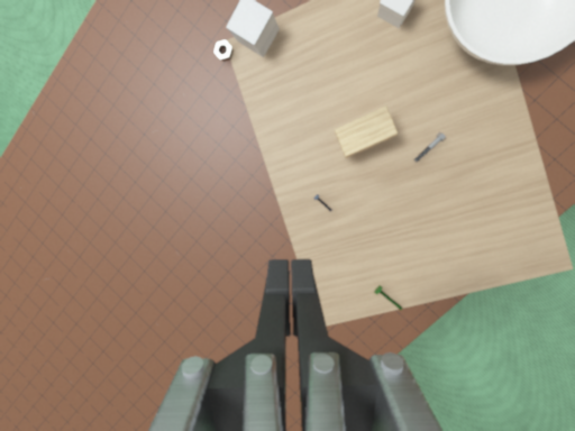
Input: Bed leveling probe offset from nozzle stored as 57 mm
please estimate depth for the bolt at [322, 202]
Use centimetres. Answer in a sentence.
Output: The camera sees the bolt at [322, 202] at a depth of 37.3cm.
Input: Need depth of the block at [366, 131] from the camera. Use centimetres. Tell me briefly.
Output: The depth at the block at [366, 131] is 32.9cm.
